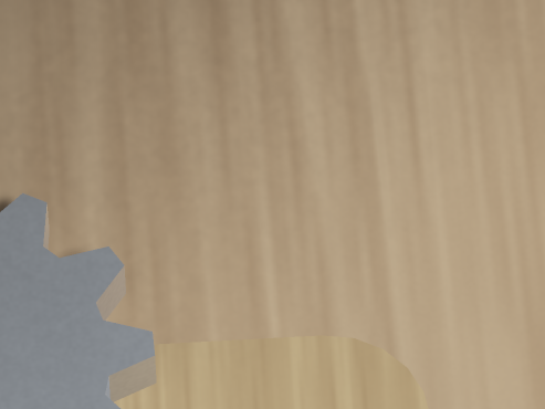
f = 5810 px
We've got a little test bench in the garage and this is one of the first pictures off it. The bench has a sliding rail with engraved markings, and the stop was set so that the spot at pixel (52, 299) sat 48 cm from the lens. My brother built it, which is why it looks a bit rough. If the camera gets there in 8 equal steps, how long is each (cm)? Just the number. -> 6
